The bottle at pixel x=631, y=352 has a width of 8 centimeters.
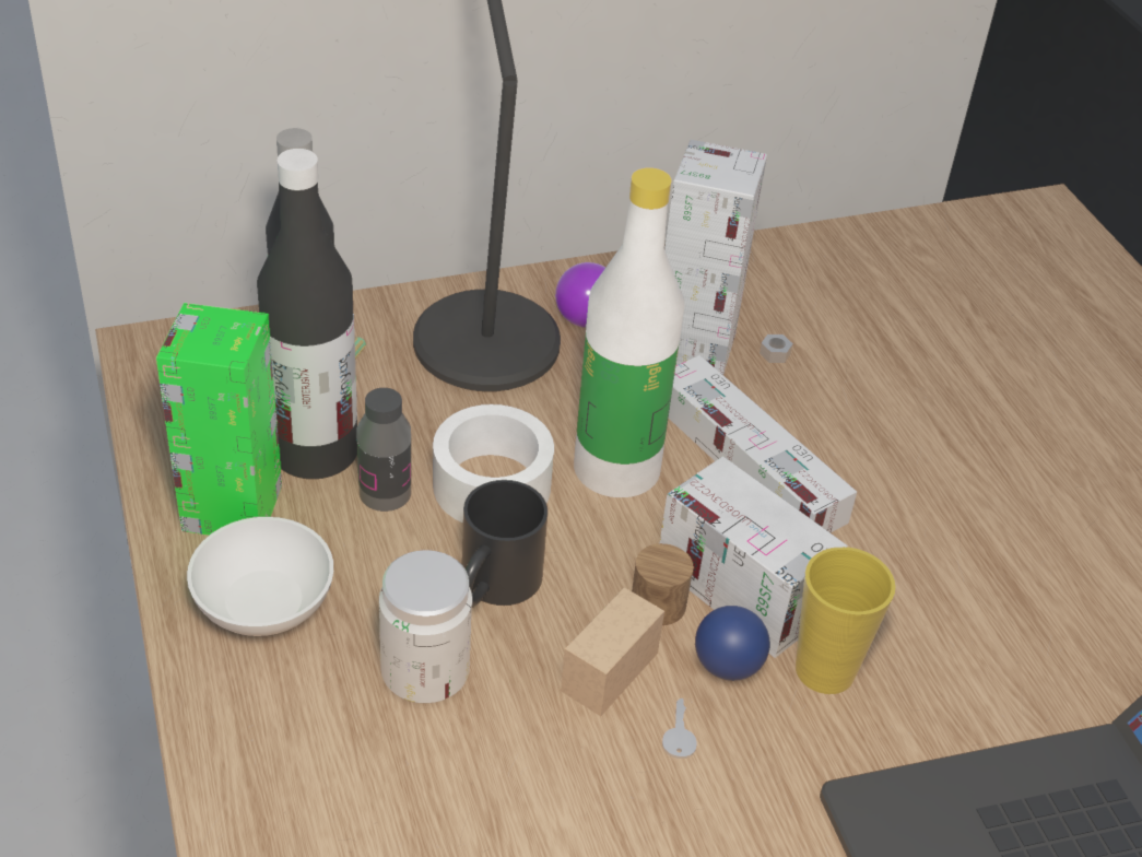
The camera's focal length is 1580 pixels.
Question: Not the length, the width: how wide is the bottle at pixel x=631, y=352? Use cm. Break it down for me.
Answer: True size ~ 8.0 cm (from the question)
There's nothing to calculate: the width is 8.0 cm.
